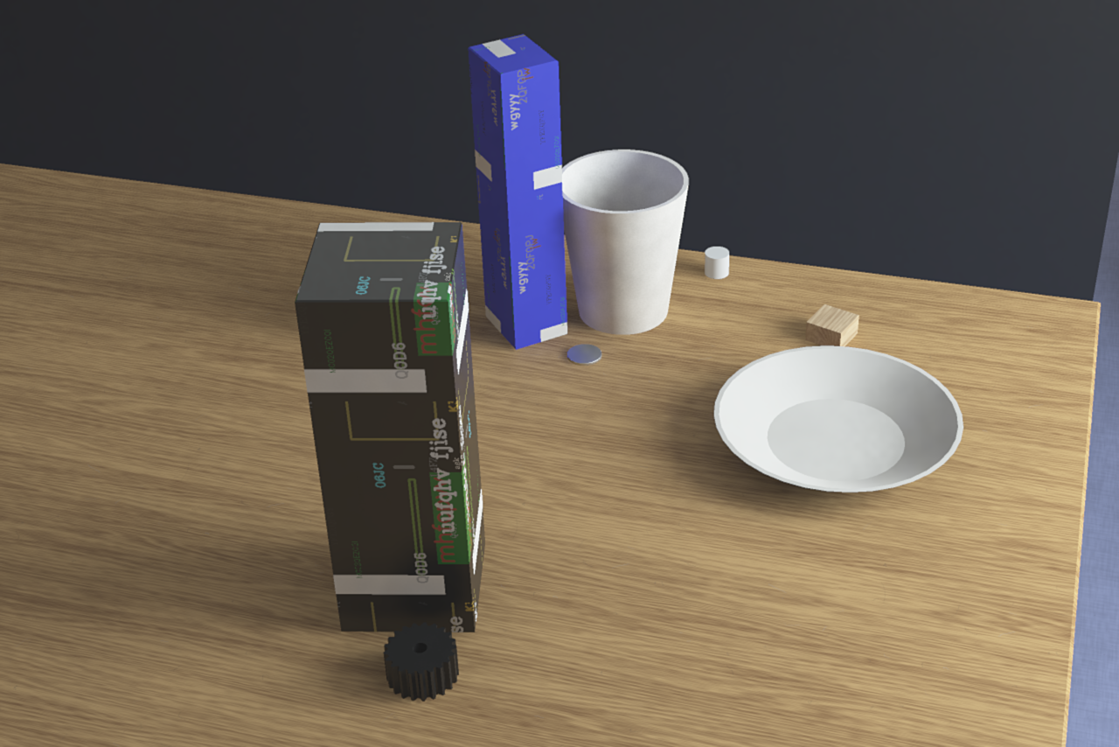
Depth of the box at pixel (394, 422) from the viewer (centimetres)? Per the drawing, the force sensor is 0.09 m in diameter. ~82.6cm
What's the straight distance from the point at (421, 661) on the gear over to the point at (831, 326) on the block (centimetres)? ~39.1cm
